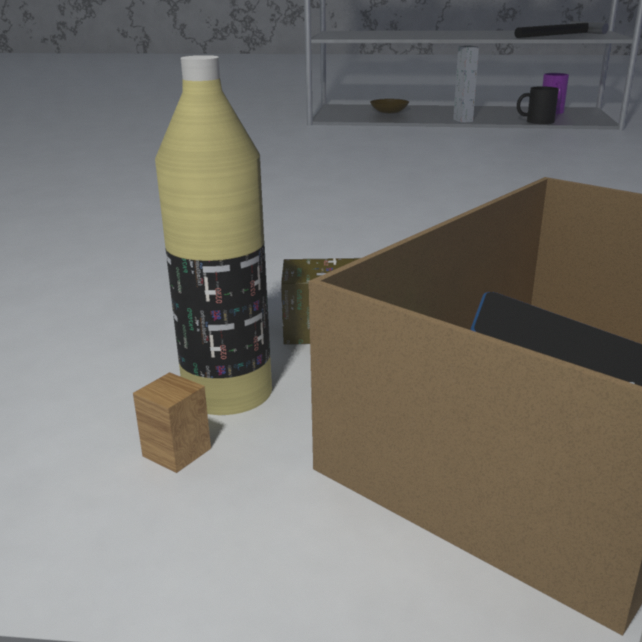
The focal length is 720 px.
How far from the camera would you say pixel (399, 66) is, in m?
3.075
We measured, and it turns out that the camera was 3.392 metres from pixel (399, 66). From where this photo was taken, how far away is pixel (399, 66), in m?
3.392
